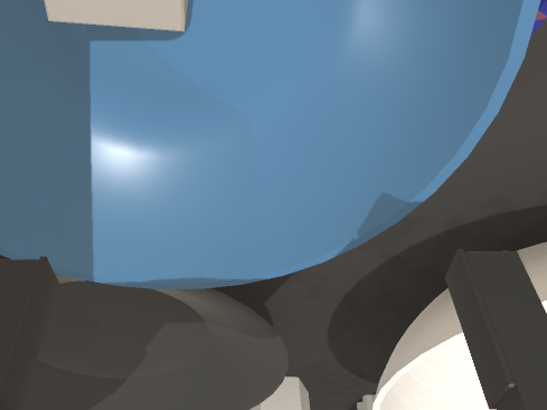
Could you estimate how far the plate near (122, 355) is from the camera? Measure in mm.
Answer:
Roughly 245 mm.
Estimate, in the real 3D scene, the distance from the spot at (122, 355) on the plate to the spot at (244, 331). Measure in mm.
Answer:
Roughly 72 mm.
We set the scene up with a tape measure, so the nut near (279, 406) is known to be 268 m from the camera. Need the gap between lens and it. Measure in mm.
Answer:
Roughly 268 mm. The 268 m figure must have the wrong number or unit.
